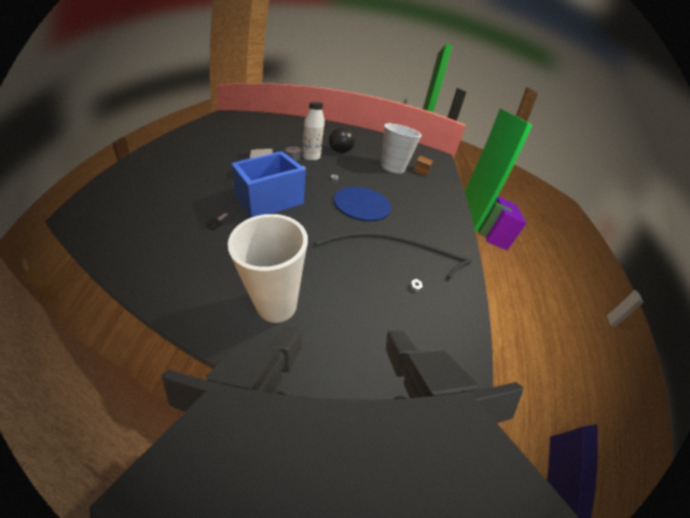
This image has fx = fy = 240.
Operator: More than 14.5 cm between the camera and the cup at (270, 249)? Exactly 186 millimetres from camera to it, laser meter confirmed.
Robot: yep
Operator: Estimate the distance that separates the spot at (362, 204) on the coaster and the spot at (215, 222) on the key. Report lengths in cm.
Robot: 20 cm
